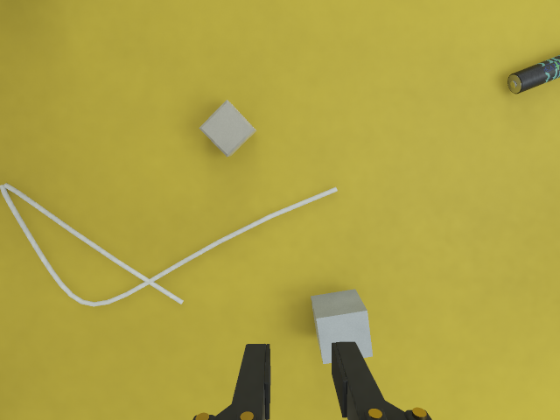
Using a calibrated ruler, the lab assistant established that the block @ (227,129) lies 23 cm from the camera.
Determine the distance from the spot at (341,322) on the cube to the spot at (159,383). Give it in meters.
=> 0.165
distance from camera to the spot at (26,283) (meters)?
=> 0.275
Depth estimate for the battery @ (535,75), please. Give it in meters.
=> 0.239
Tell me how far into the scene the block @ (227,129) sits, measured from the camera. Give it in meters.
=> 0.23
